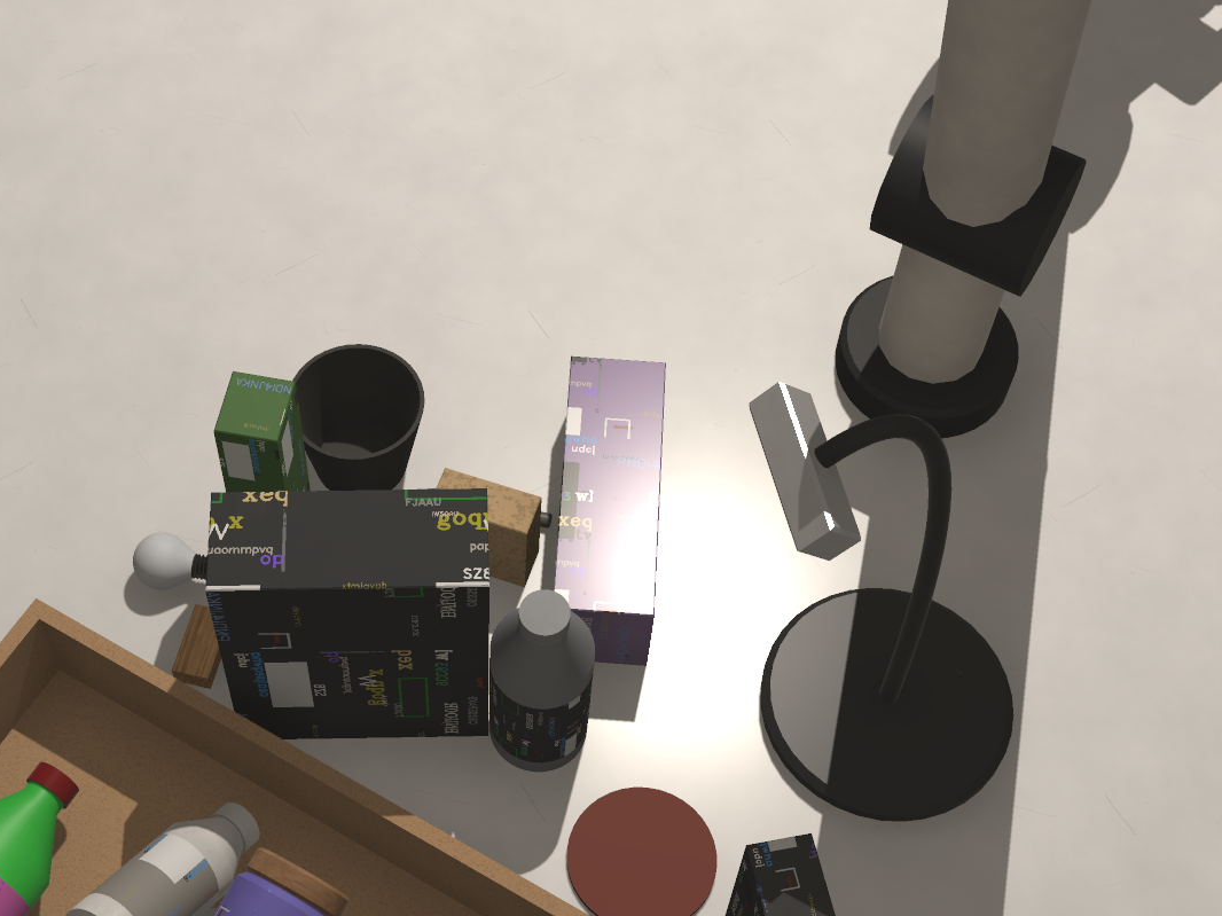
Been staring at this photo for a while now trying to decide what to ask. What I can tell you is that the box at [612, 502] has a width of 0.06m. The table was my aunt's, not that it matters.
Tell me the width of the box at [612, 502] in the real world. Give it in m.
0.06m

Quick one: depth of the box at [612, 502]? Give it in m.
1.26m

